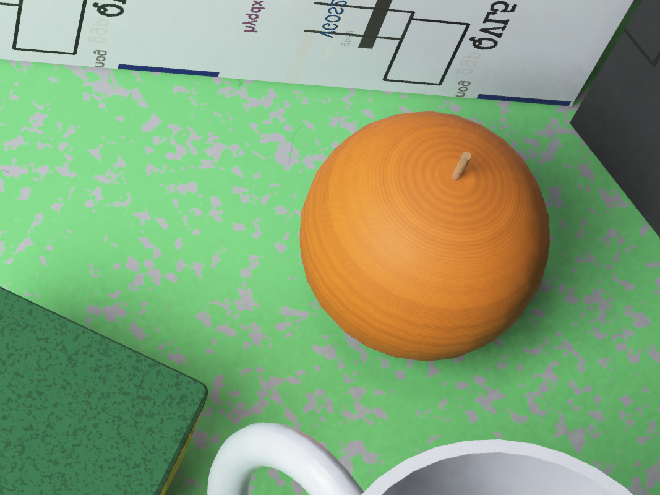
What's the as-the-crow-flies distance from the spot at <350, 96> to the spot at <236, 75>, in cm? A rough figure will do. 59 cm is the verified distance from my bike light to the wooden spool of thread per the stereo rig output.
Roughly 4 cm
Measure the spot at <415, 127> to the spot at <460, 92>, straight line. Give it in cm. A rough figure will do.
Roughly 8 cm
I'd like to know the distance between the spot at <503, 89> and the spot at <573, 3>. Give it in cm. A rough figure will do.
Roughly 5 cm
